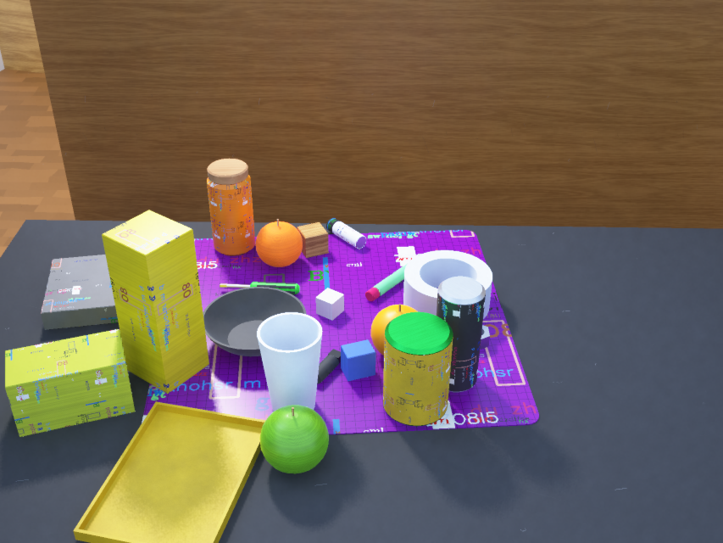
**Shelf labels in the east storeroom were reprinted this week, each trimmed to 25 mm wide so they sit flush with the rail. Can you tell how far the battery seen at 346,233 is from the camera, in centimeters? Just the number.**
127.4

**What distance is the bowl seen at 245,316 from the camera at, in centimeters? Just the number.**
111.8

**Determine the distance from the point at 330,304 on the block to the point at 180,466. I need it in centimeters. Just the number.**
30.2

